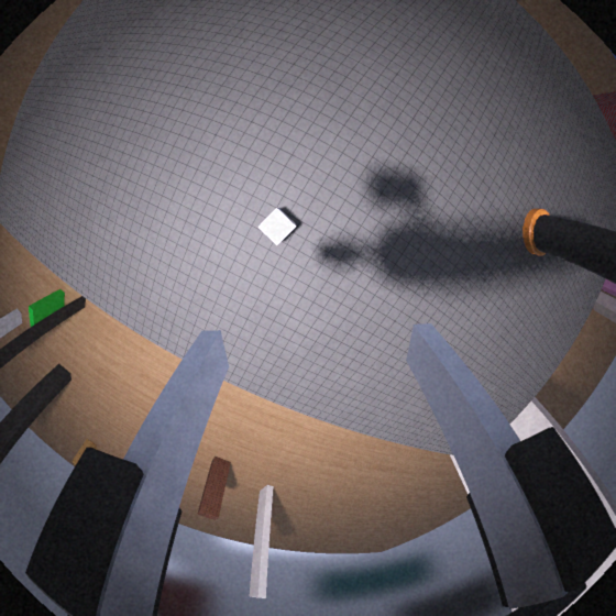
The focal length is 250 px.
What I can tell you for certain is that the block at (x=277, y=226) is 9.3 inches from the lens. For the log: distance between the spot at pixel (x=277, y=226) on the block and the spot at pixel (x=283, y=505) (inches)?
83.8 inches.

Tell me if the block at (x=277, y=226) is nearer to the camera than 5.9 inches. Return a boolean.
False

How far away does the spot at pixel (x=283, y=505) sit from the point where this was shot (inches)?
60.7 inches.

